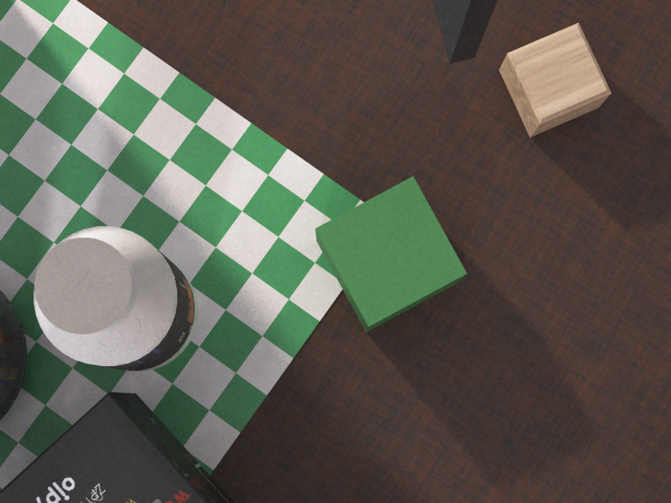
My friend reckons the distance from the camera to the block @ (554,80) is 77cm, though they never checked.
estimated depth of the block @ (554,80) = 54.1cm
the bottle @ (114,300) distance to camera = 43.5cm
